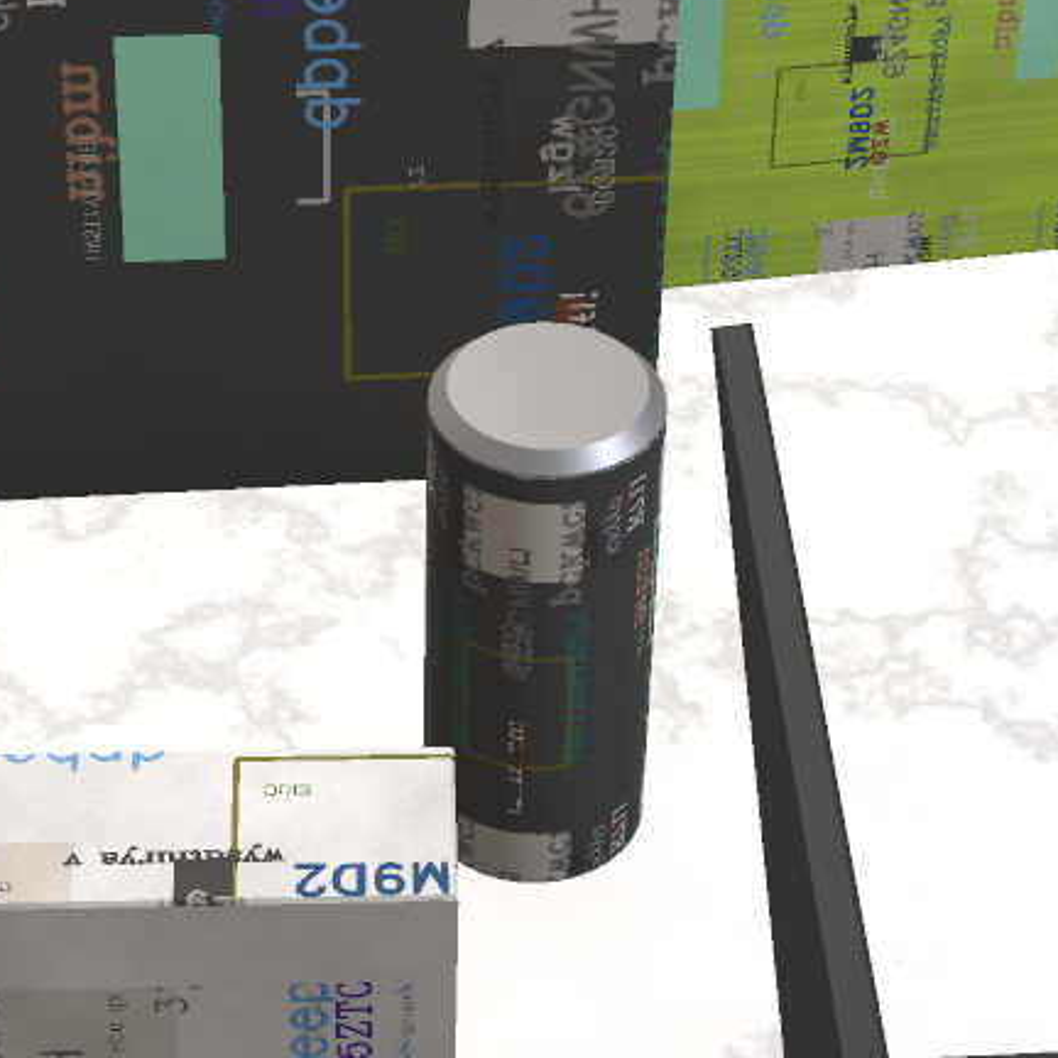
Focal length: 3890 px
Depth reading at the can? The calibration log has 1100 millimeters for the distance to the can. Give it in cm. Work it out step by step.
Distance from the camera = 110.0 cm, as given
So the depth is 110.0 cm.
